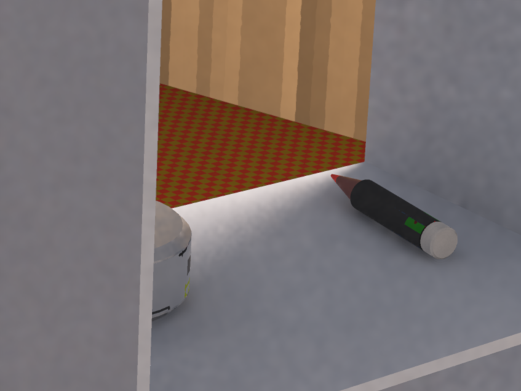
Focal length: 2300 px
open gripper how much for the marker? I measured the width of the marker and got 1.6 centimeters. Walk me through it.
True size ≈ 1.6 cm (from the question)
Answer: 1.6 cm
